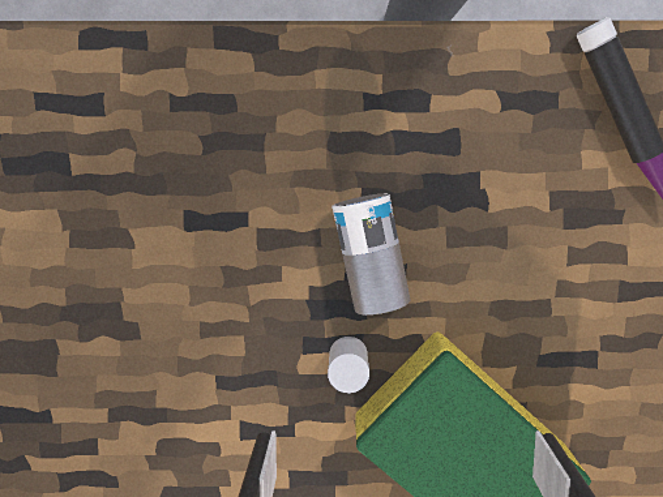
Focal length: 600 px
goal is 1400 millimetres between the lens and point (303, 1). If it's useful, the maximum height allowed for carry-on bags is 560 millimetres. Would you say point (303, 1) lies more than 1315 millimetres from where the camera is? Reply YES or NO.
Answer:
NO.
